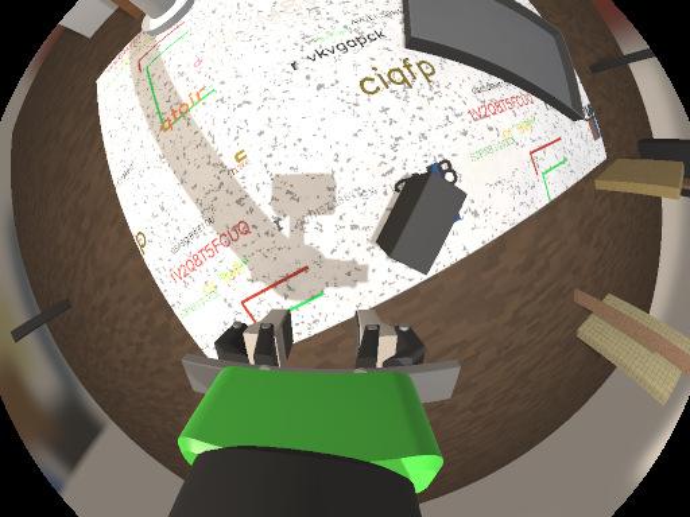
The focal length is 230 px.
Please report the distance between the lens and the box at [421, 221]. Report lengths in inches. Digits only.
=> 6.2
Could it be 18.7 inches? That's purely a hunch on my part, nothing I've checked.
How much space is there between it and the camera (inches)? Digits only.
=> 6.2
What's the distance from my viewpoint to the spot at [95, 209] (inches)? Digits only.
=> 32.9
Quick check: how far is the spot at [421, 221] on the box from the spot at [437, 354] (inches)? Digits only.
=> 47.7
